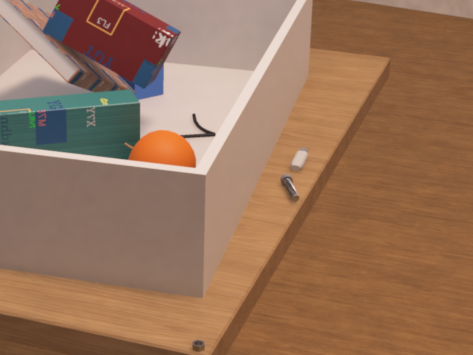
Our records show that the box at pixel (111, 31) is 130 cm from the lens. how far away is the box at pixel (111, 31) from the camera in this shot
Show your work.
Depth ~ 130.0 cm (your figure)
So the depth is 130.0 cm.
